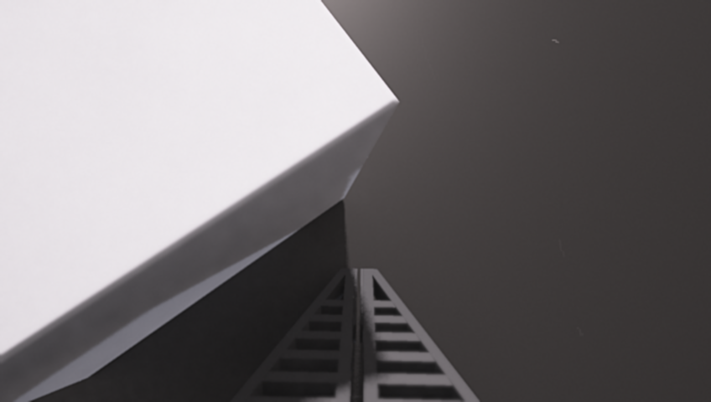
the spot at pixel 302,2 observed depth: 0.075 m.
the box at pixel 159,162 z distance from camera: 0.064 m.
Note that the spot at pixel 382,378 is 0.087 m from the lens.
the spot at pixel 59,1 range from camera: 0.067 m.
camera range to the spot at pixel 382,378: 0.087 m.
